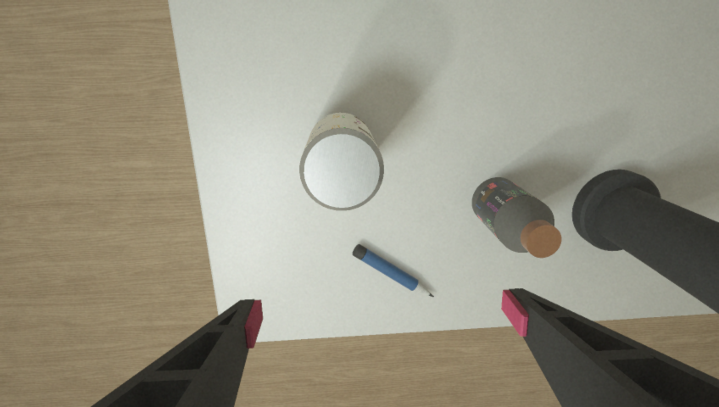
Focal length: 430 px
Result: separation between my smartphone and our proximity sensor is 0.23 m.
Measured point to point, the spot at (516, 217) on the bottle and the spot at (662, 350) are 1.38 m apart.
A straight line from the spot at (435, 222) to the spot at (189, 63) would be 0.3 m long.
